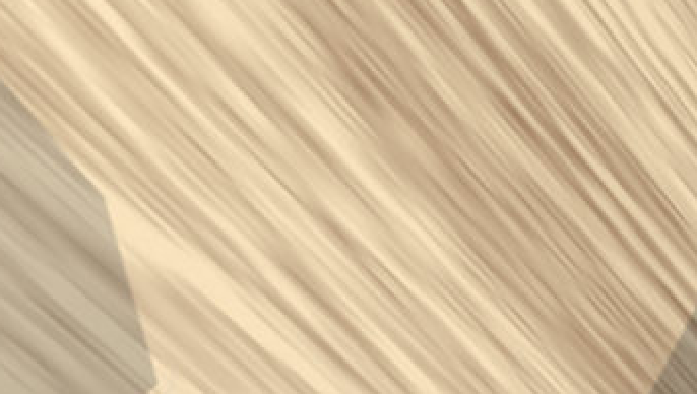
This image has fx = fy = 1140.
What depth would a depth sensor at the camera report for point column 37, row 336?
10.6 cm
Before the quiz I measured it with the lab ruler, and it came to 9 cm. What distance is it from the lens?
9 cm
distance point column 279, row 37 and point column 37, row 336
3.3 cm
